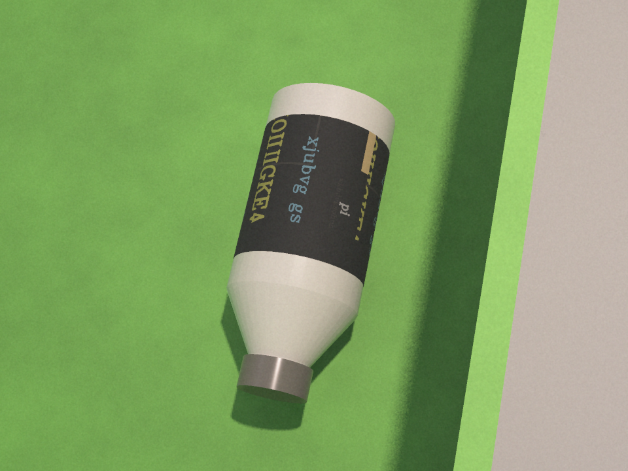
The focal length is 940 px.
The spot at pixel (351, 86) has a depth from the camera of 0.466 m.
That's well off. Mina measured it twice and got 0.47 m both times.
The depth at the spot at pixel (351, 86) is 0.47 m.
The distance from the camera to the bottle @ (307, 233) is 0.386 m.
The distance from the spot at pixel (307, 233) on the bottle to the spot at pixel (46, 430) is 0.157 m.
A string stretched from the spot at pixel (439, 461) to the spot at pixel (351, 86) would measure 0.187 m.
